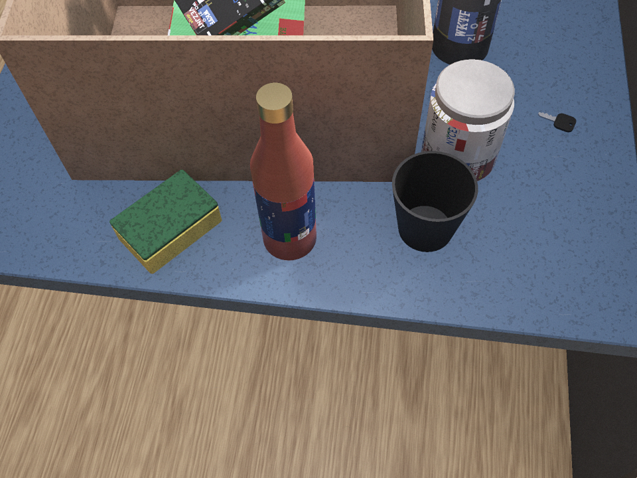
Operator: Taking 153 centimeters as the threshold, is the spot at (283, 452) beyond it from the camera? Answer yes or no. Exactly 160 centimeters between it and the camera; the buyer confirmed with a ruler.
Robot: Yes.
